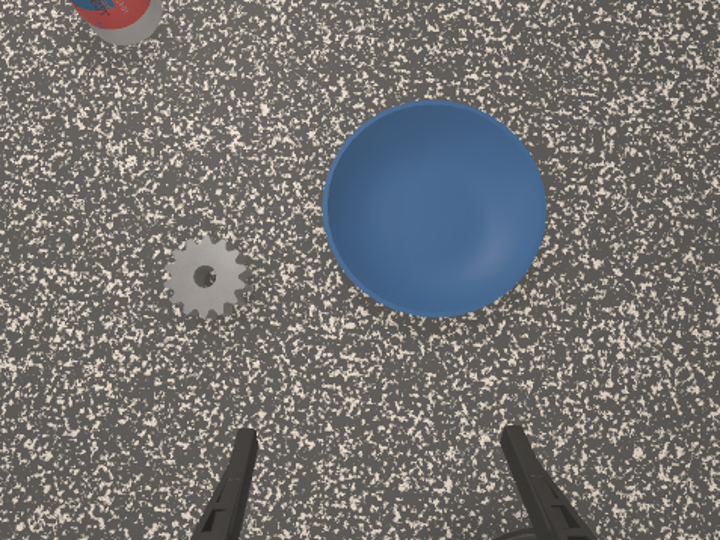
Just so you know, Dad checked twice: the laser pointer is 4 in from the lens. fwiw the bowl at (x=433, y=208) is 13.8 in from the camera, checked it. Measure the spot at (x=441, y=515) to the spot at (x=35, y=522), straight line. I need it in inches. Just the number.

12.7

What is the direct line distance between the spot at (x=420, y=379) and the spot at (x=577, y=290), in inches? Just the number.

5.9

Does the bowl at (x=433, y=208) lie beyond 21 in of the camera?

no

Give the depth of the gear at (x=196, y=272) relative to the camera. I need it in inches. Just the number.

12.7

